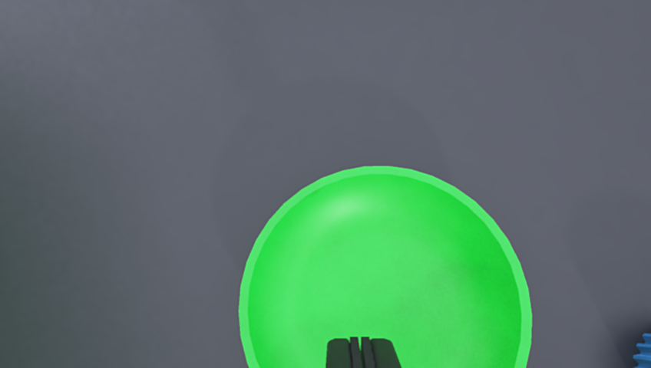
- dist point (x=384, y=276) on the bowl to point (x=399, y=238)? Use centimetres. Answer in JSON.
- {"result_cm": 1.6}
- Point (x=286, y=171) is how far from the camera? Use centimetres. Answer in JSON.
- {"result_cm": 17.5}
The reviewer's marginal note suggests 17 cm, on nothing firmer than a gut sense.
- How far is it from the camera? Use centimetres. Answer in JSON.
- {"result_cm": 17.5}
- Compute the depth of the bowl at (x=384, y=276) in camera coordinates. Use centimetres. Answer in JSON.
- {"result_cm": 15.2}
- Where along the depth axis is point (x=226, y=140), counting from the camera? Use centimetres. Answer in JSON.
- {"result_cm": 18.3}
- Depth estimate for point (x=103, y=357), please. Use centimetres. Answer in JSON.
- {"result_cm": 15.7}
